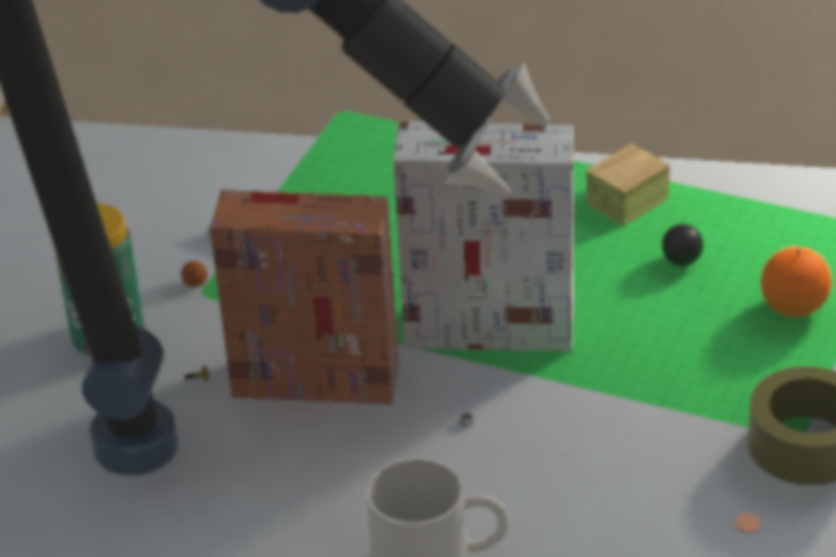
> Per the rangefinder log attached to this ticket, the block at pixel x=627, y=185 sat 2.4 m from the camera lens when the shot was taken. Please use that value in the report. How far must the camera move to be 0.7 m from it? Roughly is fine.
That would be 1.7 m.
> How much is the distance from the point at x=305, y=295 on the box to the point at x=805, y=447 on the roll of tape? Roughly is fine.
It comes to 0.5 m.
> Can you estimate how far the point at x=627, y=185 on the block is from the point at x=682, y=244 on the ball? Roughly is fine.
Straight line: 0.1 m.
